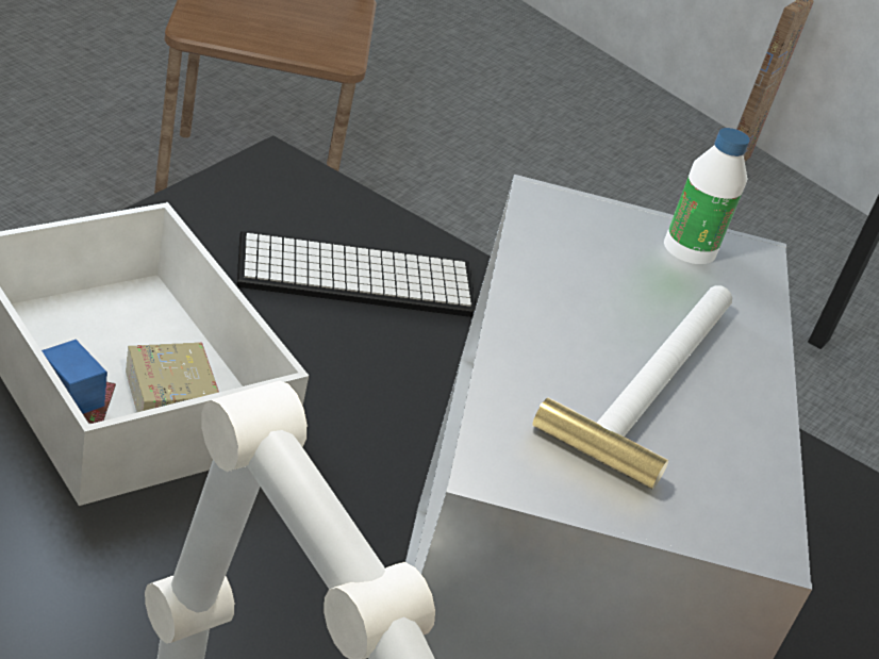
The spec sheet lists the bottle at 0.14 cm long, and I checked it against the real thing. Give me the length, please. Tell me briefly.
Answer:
That 0.14 cm doesn't fit this picture. I'd estimate 0.14 metres.
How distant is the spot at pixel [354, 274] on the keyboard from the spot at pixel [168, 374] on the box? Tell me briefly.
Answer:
Somewhere around 0.42 metres.
